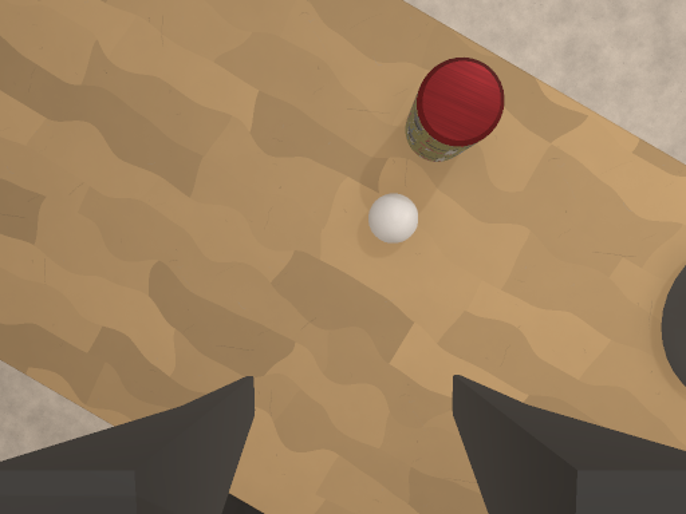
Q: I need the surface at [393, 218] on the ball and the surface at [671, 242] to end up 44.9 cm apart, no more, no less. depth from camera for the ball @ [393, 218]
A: I'd say 42.1 cm.
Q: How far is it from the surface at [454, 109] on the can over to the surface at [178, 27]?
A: ~31 cm
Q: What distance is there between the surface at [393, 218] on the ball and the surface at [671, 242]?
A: Around 29 cm.
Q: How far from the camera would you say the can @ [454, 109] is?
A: Approximately 33.7 cm.
